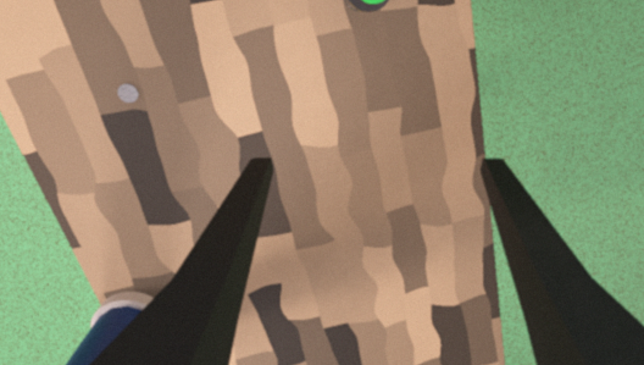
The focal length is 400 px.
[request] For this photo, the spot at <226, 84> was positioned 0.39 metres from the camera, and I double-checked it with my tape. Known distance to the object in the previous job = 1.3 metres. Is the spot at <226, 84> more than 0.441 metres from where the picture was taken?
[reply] nope
